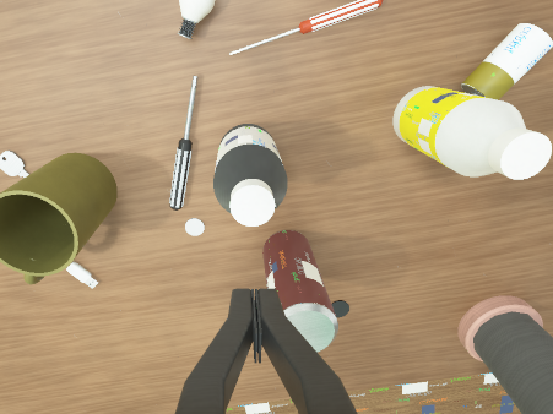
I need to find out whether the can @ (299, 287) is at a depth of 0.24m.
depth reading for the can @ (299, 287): 0.31m
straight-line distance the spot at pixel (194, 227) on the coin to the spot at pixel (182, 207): 0.03m
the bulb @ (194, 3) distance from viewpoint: 0.29m
